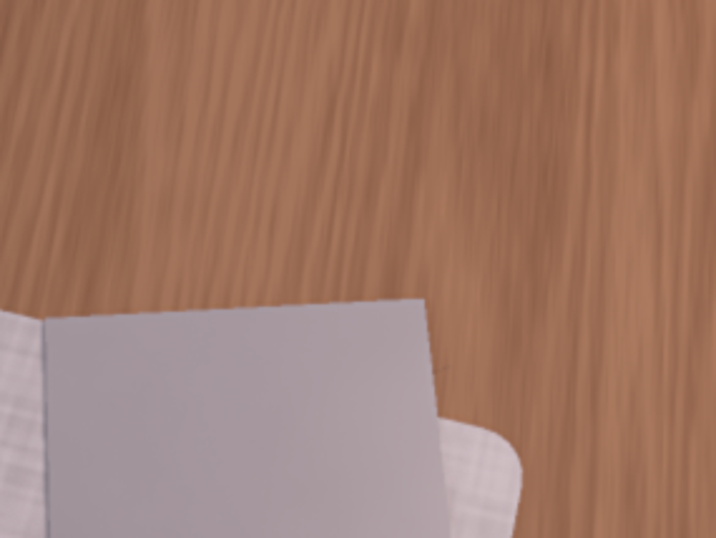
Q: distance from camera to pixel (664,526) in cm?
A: about 35.2 centimeters
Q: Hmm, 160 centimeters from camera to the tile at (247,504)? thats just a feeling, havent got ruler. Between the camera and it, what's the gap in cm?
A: about 34 centimeters
